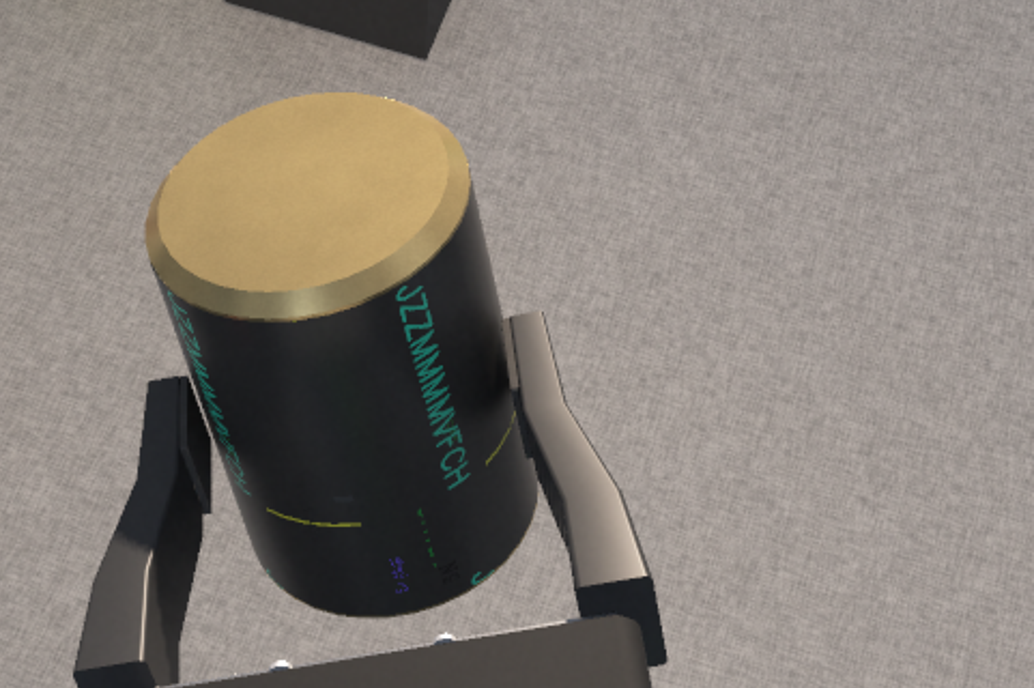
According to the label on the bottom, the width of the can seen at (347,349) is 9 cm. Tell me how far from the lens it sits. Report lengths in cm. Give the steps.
True size ≈ 9.0 cm (from the question)
Endpoints: (202, 405), (500, 305)
Apparent size = √((500 - 202)² + (405 - 305)²) = 314 px
Focal length ≈ 2300 px
Distance from the camera = focal length × true size / apparent size = 2300 × 9.0 / 314 = 65.9 cm
